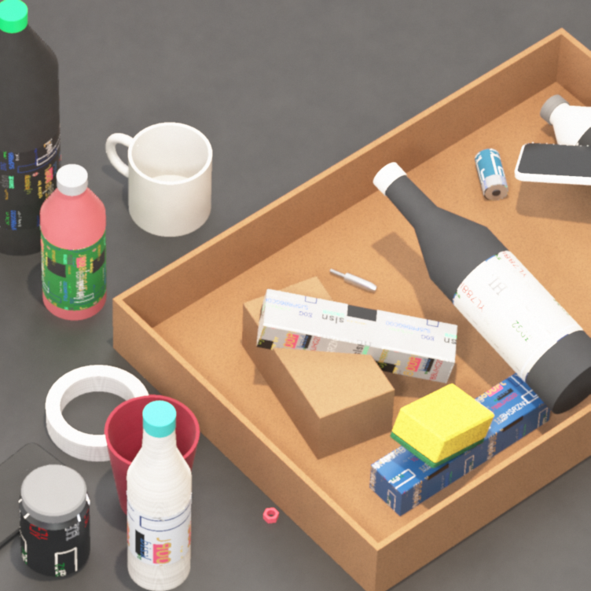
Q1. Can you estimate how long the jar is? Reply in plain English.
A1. I'd put the jar at 11 centimeters.

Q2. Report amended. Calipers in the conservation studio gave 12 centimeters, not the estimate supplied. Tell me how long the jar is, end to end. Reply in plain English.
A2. You said it's 12 centimeters.

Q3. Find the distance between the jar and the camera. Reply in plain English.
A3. That's 416 centimeters.

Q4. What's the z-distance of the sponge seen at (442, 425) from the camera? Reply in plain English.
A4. That's 422 centimeters.

